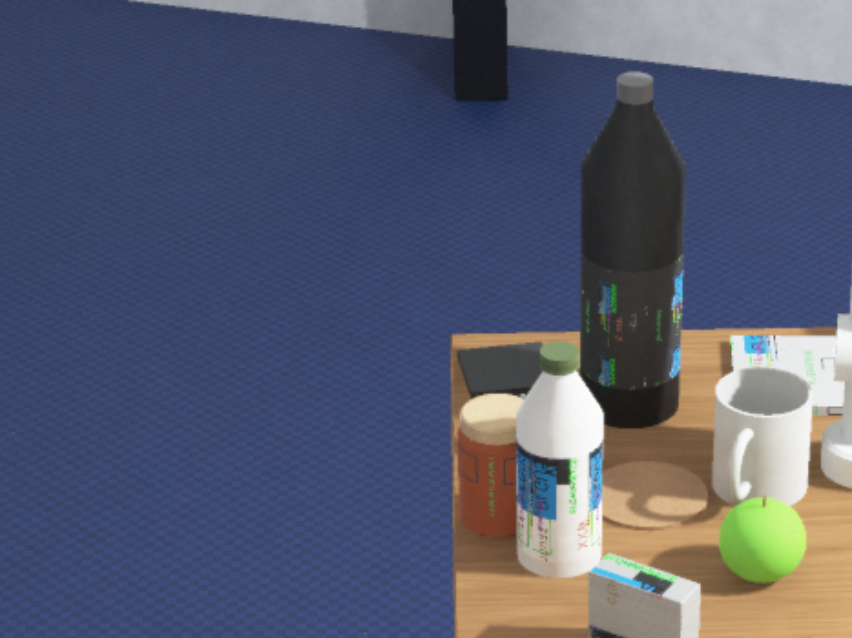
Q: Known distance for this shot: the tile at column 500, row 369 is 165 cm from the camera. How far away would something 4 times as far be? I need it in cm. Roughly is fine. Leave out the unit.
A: 660
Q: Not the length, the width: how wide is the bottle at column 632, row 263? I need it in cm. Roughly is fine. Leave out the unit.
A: 6
